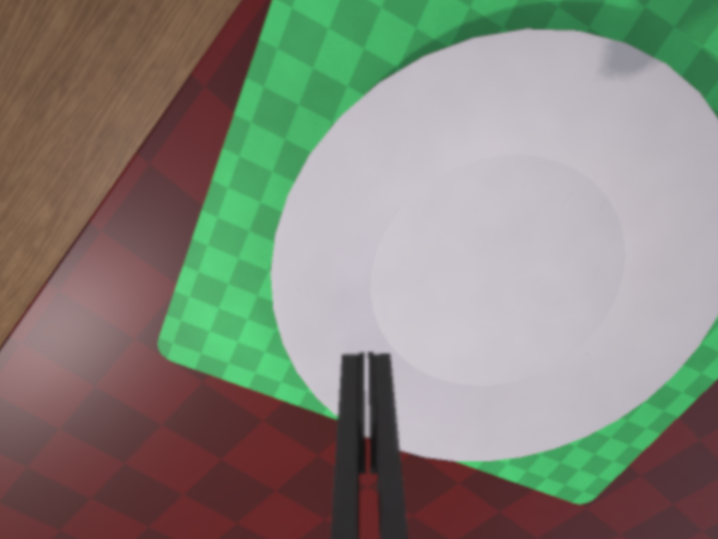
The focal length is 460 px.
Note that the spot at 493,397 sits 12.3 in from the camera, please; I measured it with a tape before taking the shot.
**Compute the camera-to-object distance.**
12.3 in

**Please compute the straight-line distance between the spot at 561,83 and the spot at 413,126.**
2.8 in

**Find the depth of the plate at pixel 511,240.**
10.6 in

